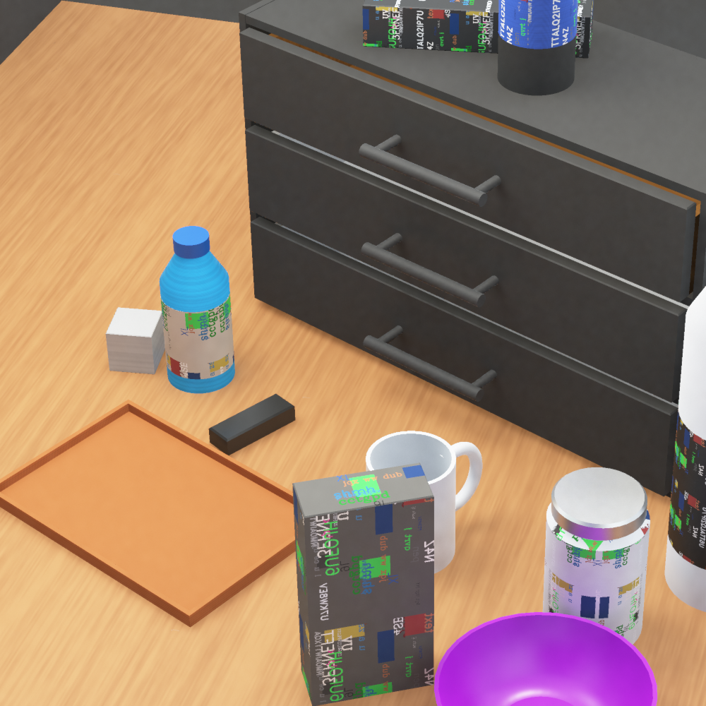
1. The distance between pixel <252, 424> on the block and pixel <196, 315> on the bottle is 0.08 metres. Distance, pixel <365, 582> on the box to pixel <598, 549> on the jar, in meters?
roughly 0.13 metres
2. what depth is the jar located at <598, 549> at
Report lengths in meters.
roughly 1.15 metres
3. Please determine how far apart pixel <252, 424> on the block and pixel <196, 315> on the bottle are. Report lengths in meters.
0.08 metres
